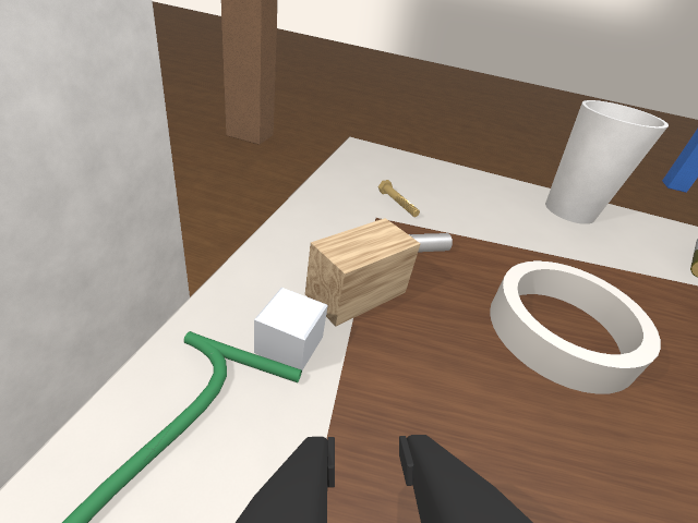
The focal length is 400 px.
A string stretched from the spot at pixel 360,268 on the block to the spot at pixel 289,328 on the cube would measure 5.3 cm.
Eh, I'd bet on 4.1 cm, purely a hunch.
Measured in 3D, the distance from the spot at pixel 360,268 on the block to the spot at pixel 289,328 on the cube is 5.3 cm.
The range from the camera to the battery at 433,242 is 31.7 cm.
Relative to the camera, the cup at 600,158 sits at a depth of 36.3 cm.
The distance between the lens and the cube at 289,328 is 20.2 cm.
